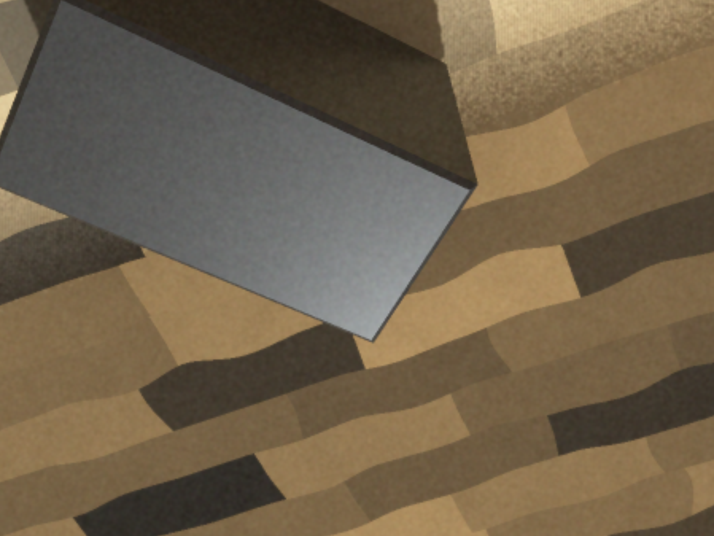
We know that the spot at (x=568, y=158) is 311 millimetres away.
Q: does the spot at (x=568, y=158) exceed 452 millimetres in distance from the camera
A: nope
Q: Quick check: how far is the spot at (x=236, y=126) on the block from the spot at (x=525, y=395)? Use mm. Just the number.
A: 167
